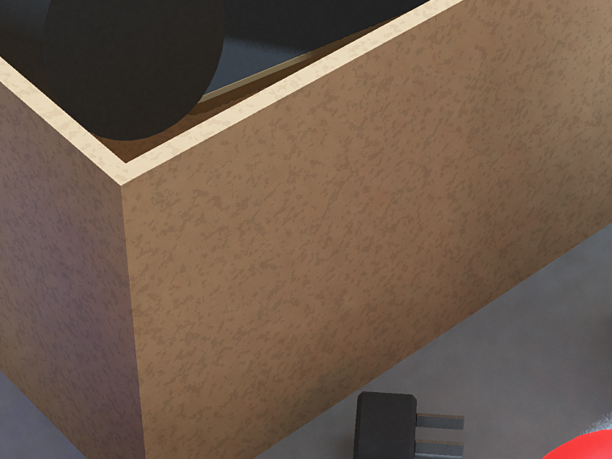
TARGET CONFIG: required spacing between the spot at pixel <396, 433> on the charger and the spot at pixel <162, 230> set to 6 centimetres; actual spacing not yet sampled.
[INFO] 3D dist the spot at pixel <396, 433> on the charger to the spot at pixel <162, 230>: 13.9 centimetres.
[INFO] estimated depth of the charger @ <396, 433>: 65.9 centimetres.
